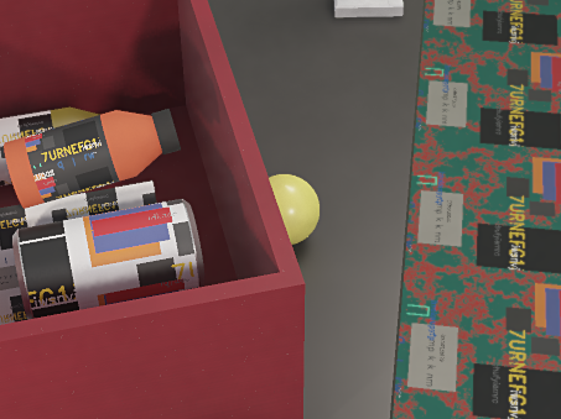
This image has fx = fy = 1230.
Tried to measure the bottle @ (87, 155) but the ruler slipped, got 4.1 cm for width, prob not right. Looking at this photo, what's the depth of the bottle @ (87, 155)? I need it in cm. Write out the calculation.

Real size ≈ 4.7 cm
Opposite edges: (83, 120), (102, 186)
Size in pixels = √((102 − 83)² + (186 − 120)²) = 69 px
Distance from the camera = focal length × real size / size in pixels = 1230 × 4.7 / 69 = 83.8 cm
